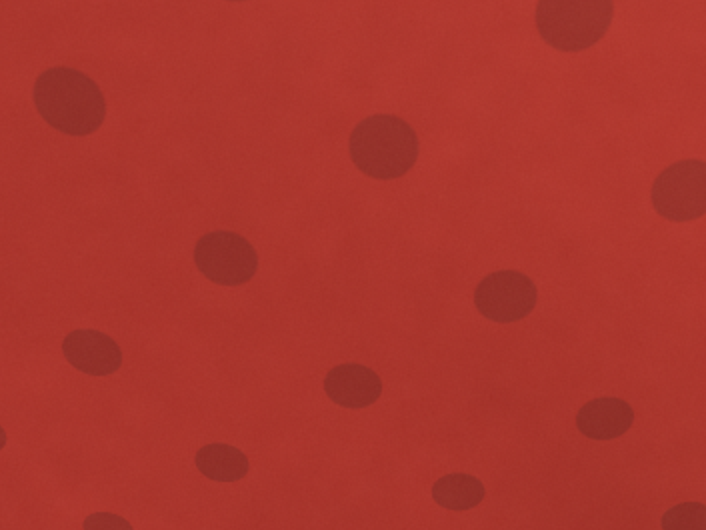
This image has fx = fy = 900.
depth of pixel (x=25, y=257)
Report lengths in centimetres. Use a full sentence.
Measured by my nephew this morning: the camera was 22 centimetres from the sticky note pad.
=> The z-distance from the camera to pixel (x=25, y=257) is 11.7 centimetres.
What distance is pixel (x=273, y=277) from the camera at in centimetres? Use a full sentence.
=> Seen from the camera, pixel (x=273, y=277) lies at a depth of 11.5 centimetres.
